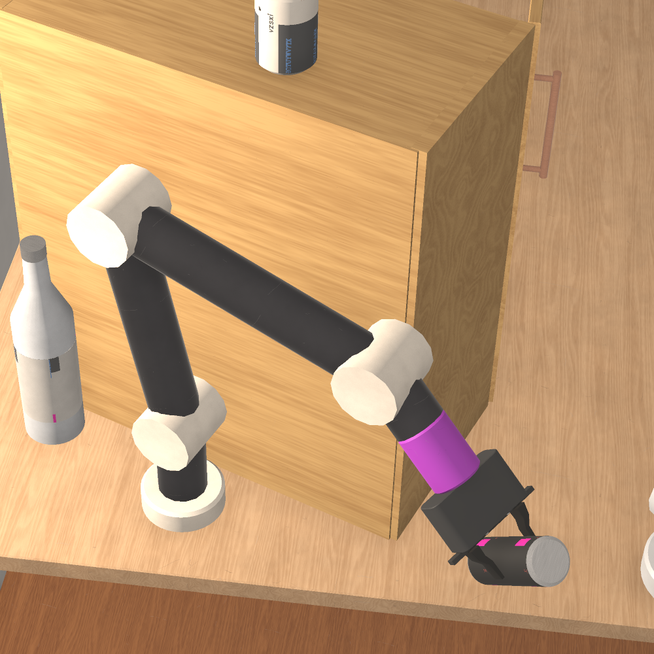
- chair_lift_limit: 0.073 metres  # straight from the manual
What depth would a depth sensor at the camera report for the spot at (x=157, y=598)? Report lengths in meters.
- 3.05 meters.
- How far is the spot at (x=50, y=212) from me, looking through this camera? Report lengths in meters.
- 1.97 meters.
